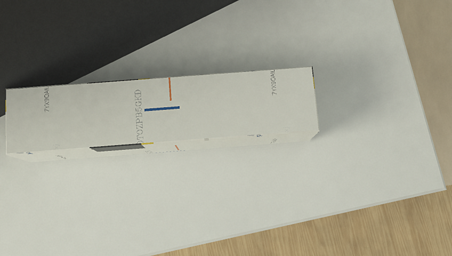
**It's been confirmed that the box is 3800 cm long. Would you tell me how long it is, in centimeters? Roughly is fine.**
About 19 cm, going by the photo. Is 3800 cm a typo?

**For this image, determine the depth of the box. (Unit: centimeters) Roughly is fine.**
~33 cm.

